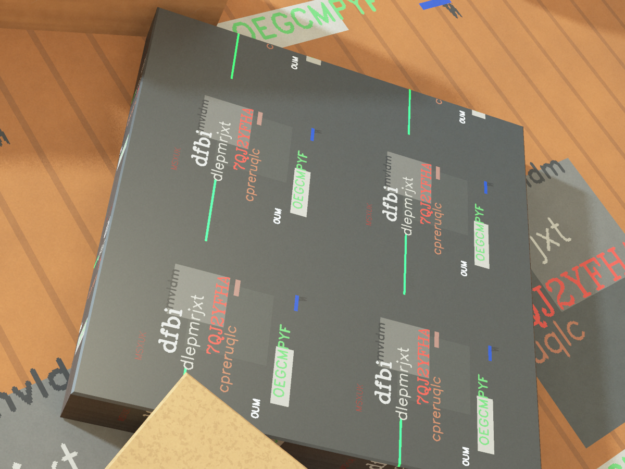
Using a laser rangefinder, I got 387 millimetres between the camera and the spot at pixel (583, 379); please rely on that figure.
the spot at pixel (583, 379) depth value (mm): 387
